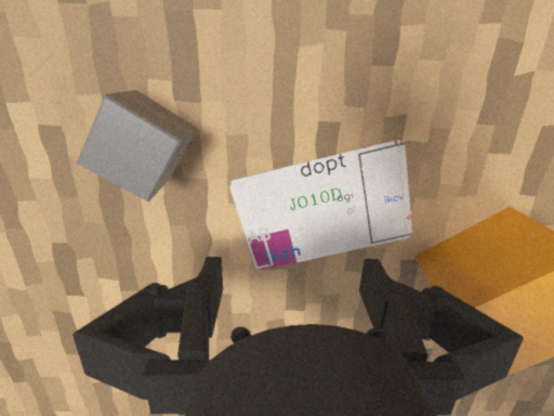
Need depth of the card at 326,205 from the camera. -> Maybe 15.9 cm.
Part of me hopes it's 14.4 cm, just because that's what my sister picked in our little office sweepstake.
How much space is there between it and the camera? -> The card at 326,205 sits about 15.9 cm away.
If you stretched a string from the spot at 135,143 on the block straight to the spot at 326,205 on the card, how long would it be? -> 9.1 cm
